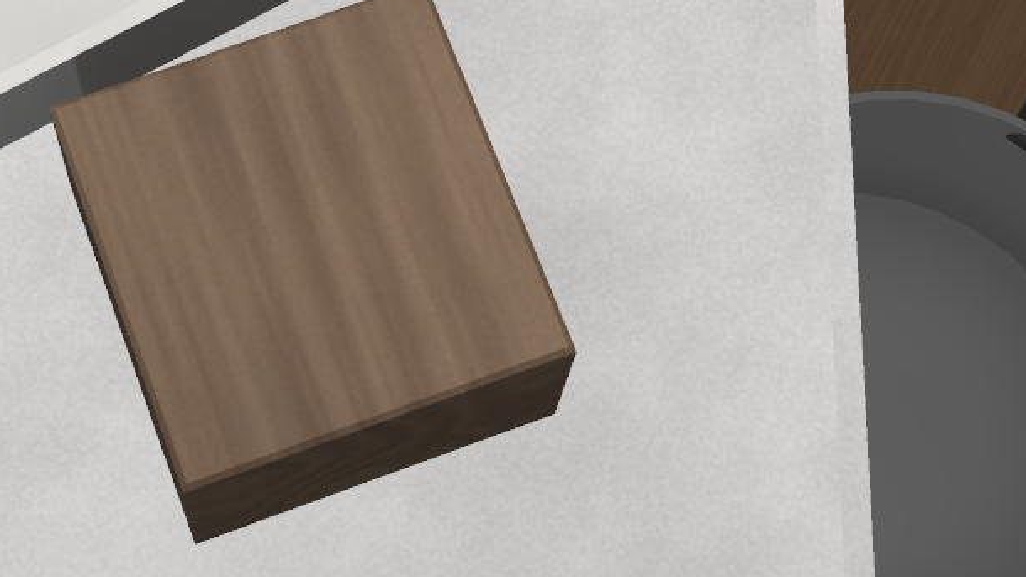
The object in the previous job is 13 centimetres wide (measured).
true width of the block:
5.3 centimetres
